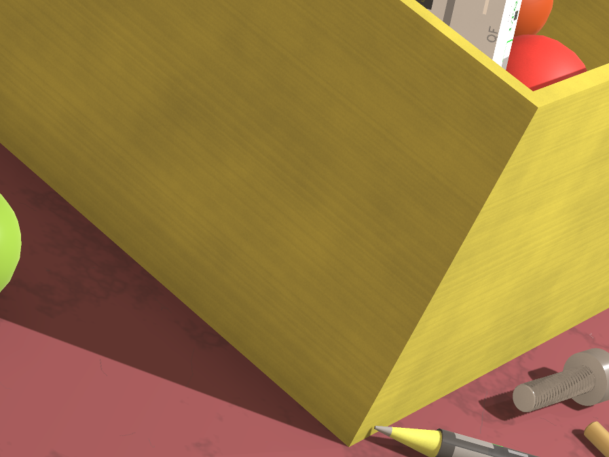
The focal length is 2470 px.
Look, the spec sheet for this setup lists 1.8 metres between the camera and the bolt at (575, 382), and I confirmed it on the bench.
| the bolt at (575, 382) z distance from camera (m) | 1.8 |
